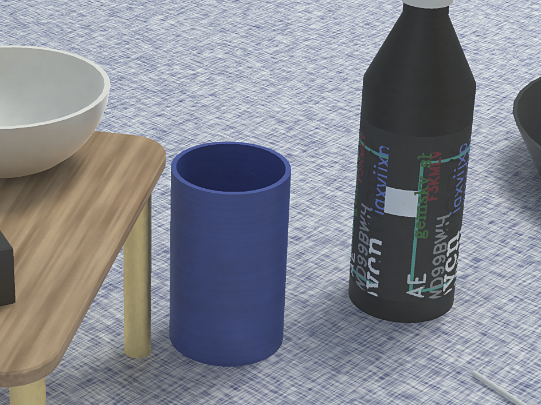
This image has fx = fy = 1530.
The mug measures 6.6 centimeters across.
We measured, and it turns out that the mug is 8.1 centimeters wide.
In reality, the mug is 8.1 centimeters wide.
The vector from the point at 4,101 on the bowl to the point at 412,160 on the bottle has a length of 28.9 centimeters.
